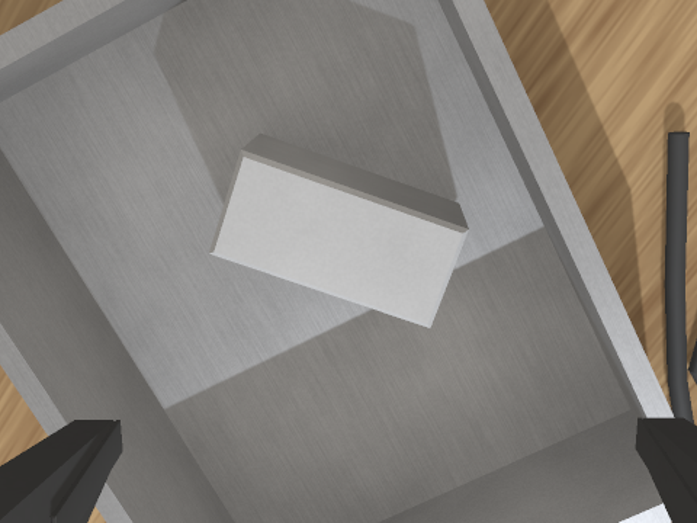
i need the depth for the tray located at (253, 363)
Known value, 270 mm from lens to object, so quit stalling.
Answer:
270 mm
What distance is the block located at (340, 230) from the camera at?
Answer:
221 mm
